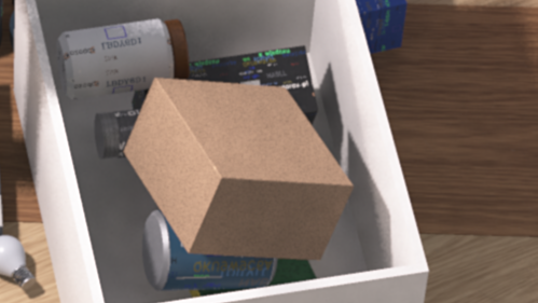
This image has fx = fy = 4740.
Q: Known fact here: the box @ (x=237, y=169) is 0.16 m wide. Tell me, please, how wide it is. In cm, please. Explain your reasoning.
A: True size: about 16.0 cm, as given
Answer: 16.0 cm
